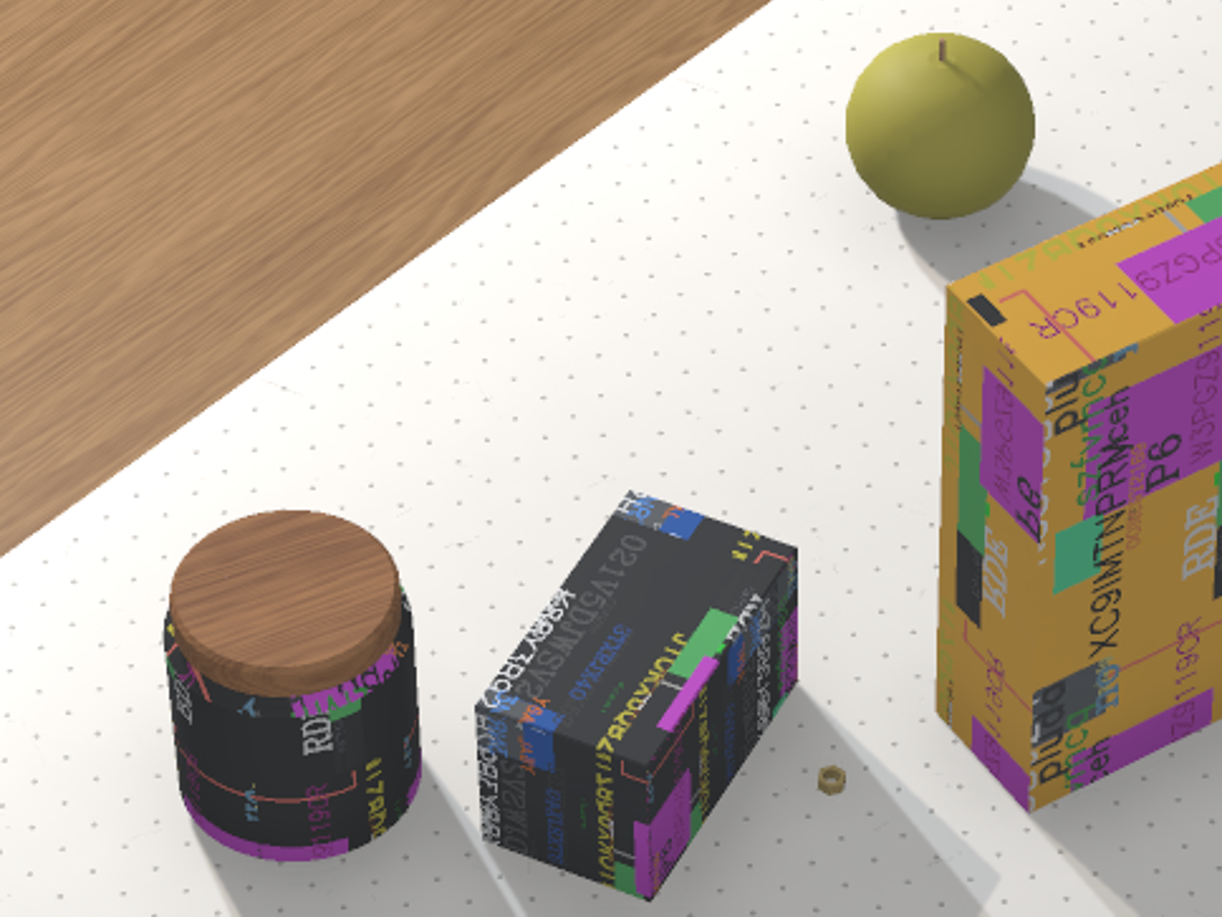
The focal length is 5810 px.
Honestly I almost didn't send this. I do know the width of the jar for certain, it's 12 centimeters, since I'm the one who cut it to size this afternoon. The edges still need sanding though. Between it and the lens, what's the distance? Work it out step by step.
Actual size = 12.0 cm (given)
Edges: (170, 693), (414, 677)
Apparent size = √((414 - 170)² + (693 - 677)²) = 245 px
Distance = focal length × actual size / apparent size = 5810 × 12.0 / 245 = 284.6 cm
